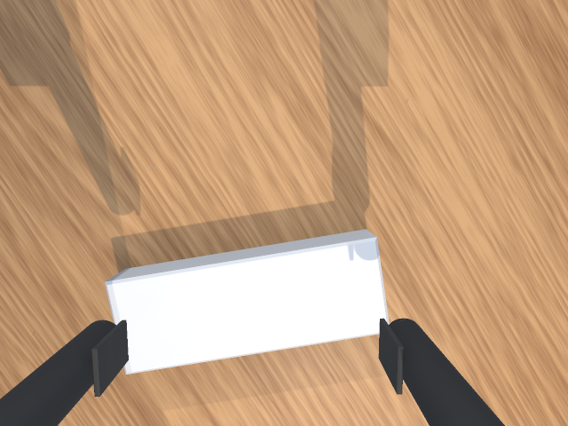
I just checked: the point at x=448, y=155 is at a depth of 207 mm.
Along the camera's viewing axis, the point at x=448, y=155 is 207 mm out.
